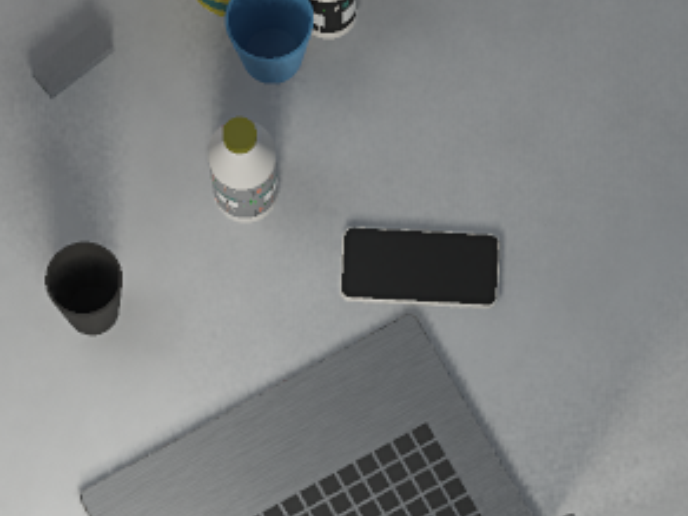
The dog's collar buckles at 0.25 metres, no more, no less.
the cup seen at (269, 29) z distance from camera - 3.29 metres.
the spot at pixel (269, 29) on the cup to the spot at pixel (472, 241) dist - 0.28 metres.
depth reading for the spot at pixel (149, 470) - 3.17 metres.
